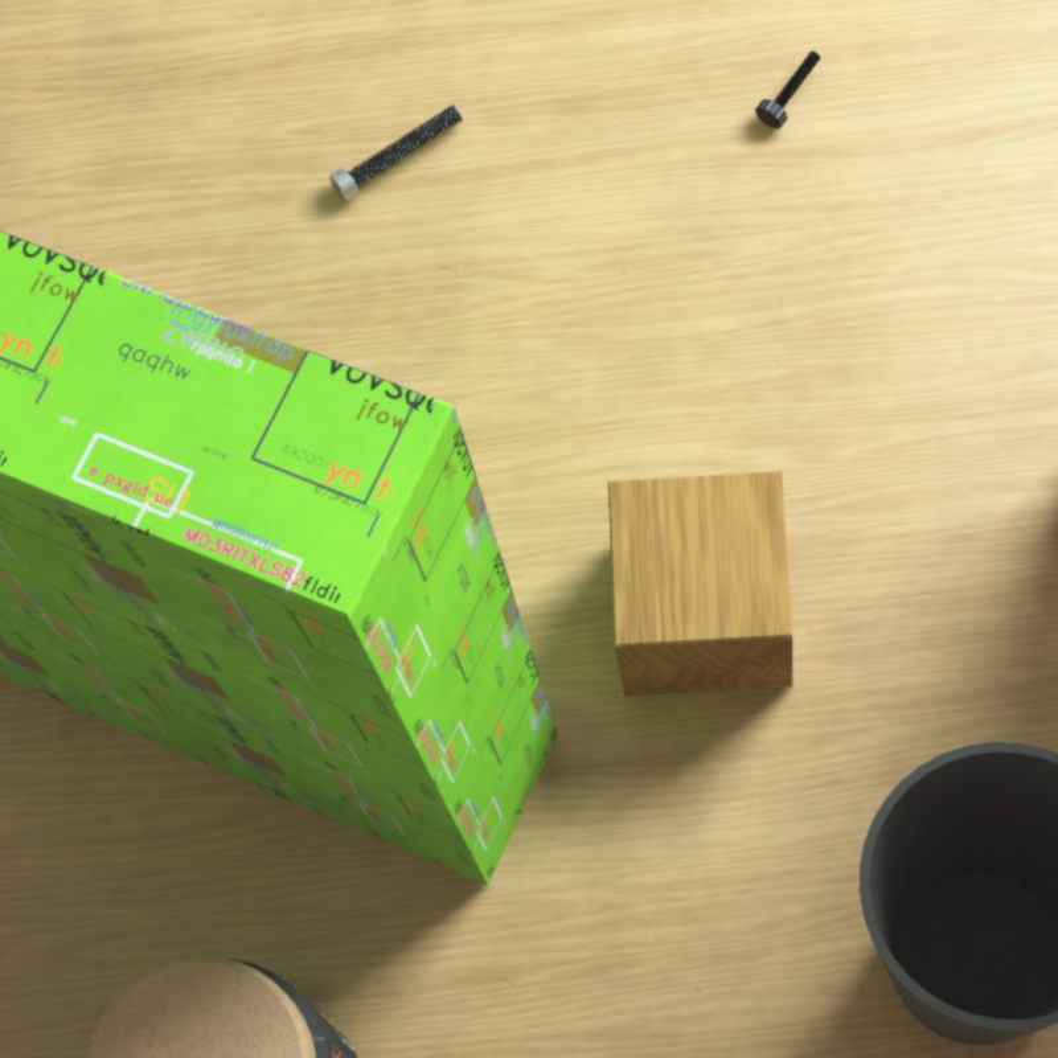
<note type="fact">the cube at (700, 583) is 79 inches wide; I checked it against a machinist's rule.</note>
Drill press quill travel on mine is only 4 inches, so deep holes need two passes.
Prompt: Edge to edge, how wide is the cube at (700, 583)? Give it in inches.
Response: 79 inches can't be right. It looks like about 2.2 inches.

